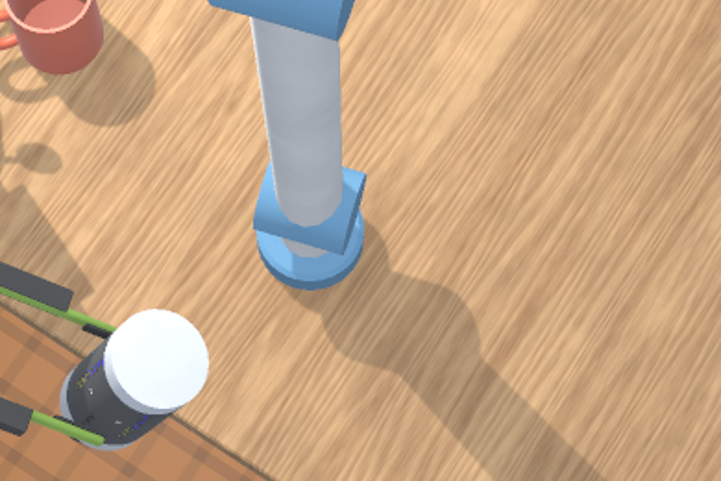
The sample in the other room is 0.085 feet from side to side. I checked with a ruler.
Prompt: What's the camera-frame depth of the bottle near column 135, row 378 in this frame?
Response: Measured from the camera, the bottle near column 135, row 378 is 4.1 feet away.

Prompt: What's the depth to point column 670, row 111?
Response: Point column 670, row 111 has a depth from the camera of 5.6 feet.

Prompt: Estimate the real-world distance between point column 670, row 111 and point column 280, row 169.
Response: The straight-line distance between point column 670, row 111 and point column 280, row 169 is 1.4 feet.

